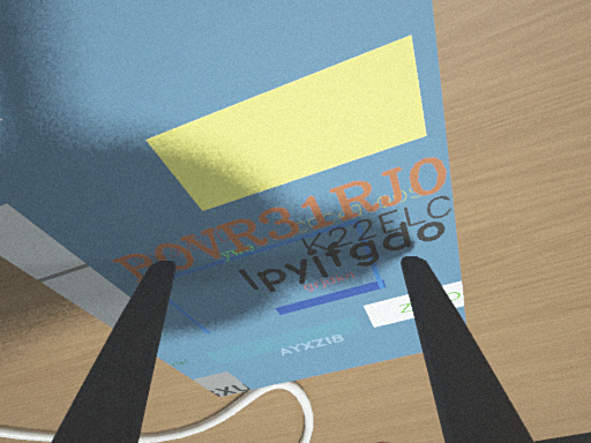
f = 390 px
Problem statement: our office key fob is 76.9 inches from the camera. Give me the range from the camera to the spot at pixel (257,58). around 2.9 inches
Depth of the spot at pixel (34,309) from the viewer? around 5.8 inches
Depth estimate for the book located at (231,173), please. around 3.6 inches
